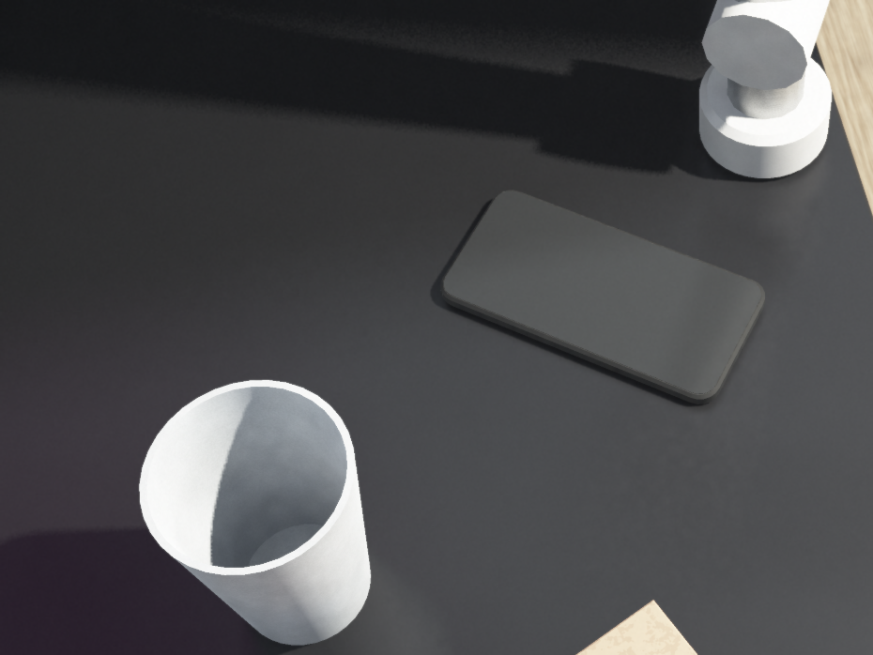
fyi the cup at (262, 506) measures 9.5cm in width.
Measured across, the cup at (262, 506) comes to 9.5cm.
